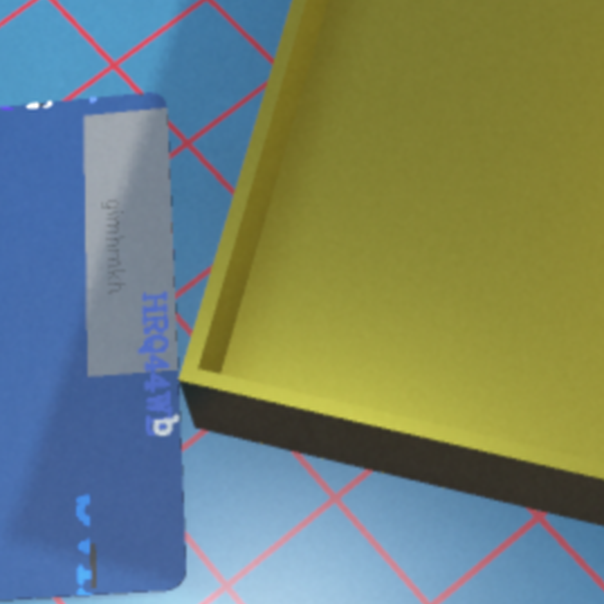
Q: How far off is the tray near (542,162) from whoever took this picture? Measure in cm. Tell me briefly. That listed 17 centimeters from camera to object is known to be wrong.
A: 18.7 centimeters from the camera.
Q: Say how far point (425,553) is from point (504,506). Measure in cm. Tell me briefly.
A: approx 1.4 centimeters
